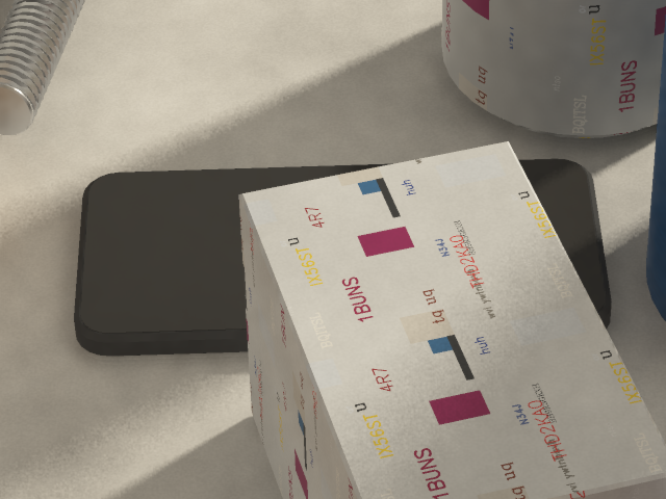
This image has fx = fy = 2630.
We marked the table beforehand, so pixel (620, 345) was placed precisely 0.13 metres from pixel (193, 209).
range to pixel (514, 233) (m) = 0.643
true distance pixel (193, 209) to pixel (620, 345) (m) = 0.13
